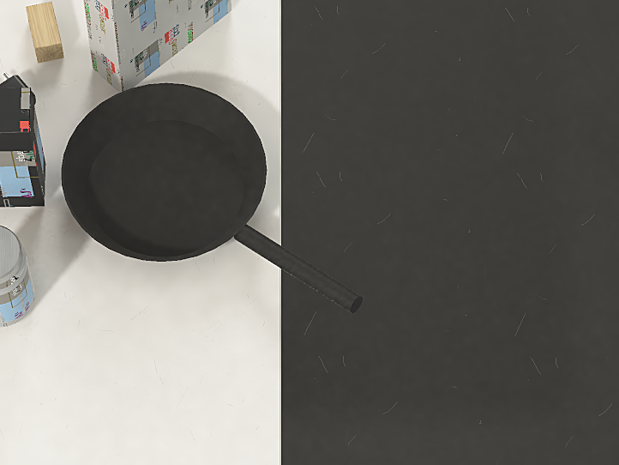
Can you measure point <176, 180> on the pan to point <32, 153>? 20 centimeters
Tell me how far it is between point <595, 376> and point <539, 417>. 11 centimeters
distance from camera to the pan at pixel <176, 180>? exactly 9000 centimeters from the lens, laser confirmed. Roughly 218 centimeters. The 9000 centimeters figure must have the wrong number or unit.
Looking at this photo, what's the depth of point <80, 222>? 211 centimeters
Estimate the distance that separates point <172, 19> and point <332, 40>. 84 centimeters
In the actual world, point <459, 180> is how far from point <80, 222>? 94 centimeters
